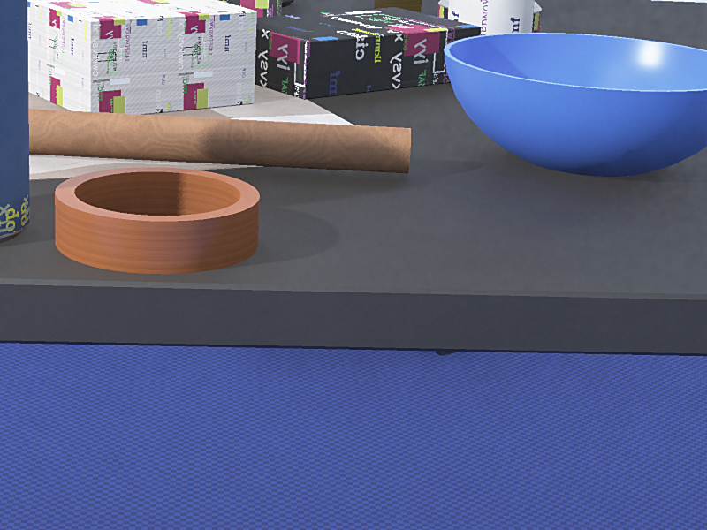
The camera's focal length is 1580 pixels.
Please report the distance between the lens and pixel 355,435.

The scene depth at pixel 355,435 is 2.37 metres.

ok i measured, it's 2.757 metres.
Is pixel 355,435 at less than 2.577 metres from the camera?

no

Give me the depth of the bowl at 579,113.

The bowl at 579,113 has a depth from the camera of 0.977 metres.

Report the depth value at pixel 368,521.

The scene depth at pixel 368,521 is 2.446 metres.

